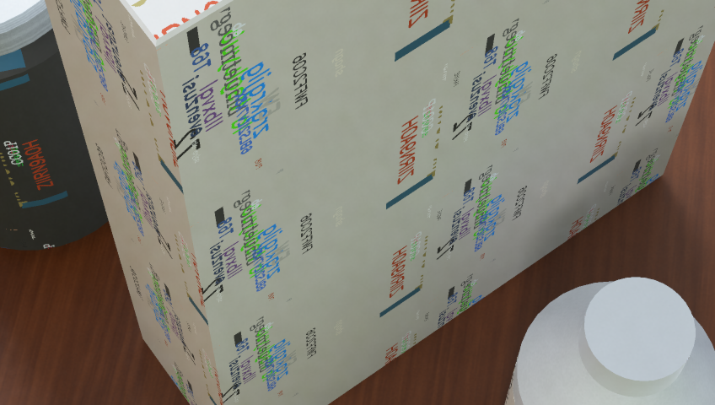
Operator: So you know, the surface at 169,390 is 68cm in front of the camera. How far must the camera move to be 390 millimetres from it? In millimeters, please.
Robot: 290 millimetres
